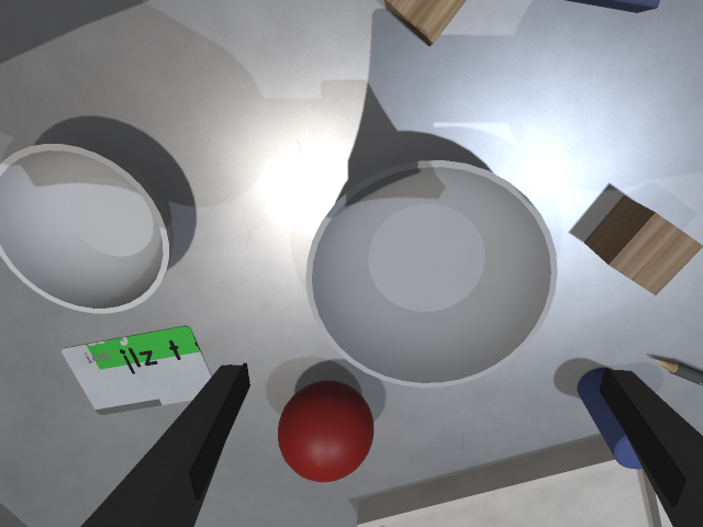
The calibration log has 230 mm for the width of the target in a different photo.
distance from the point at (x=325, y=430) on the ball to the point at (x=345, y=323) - 59 mm
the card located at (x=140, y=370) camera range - 300 mm
